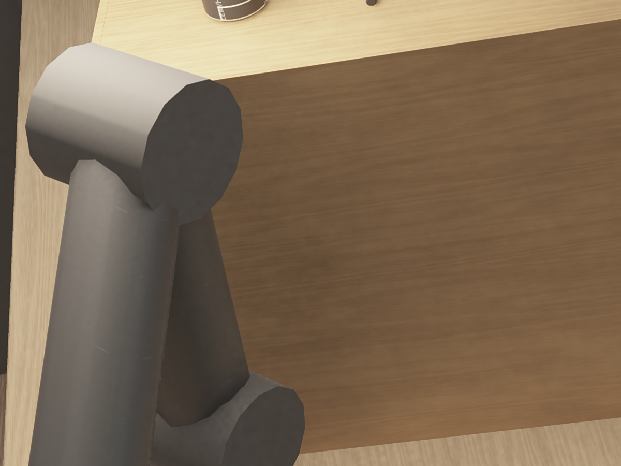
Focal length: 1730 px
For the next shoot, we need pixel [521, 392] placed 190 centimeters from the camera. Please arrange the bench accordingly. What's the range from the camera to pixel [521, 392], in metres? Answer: 1.538
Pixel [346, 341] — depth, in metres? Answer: 1.502
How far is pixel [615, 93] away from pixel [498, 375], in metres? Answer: 0.32
